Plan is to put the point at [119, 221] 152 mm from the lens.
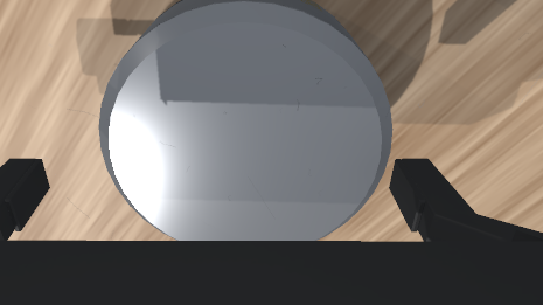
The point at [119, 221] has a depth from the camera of 173 mm.
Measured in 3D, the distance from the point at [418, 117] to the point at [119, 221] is 127 mm.
